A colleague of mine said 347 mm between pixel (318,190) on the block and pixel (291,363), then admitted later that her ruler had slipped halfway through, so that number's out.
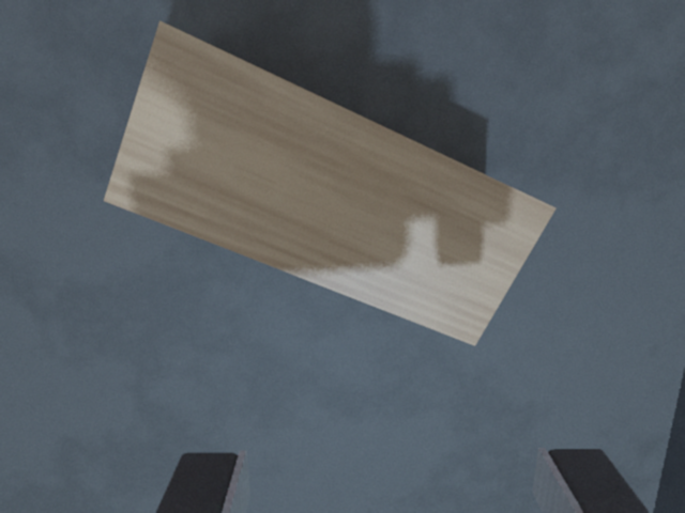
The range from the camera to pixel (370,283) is 163 mm.
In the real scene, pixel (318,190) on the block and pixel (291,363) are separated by 122 mm, point to point.
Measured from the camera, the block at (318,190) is 152 mm away.
